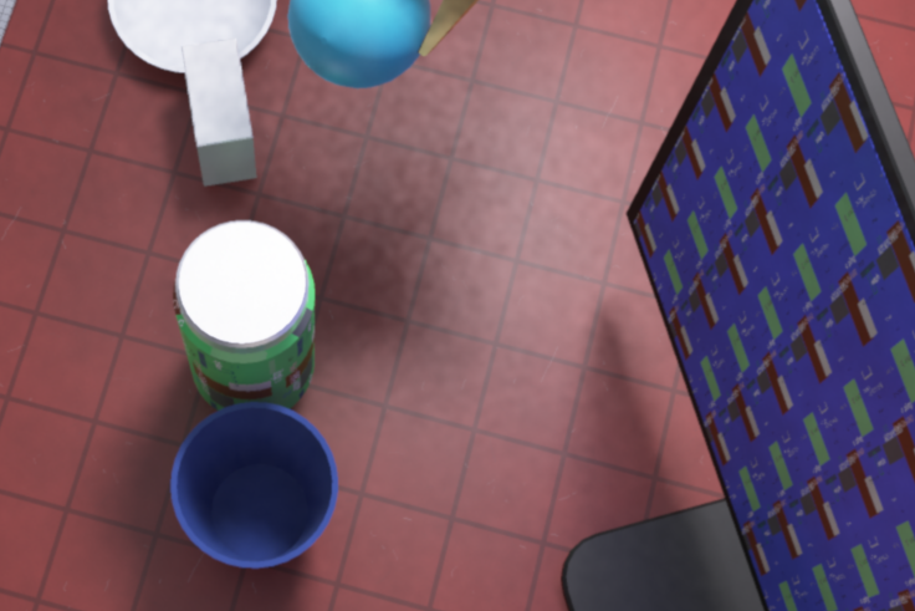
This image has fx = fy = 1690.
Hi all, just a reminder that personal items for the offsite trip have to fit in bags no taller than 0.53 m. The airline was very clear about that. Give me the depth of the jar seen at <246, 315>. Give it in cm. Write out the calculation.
Actual size ≈ 6.7 cm
Edge pixels: (177, 316), (314, 313)
Apparent size = √((314 − 177)² + (316 − 313)²) = 137 px
Distance from the camera = focal length × actual size ÷ apparent size = 1690 × 6.7 ÷ 137 = 82.6 cm
